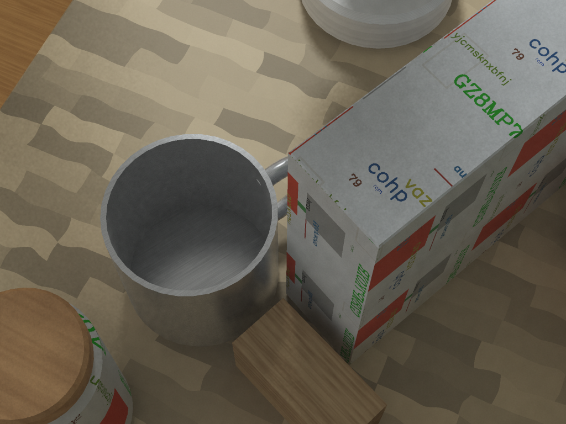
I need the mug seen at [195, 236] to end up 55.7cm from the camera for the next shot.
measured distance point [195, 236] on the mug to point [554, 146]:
21.7cm
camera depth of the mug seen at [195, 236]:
57.8cm
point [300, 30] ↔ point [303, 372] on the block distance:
24.9cm
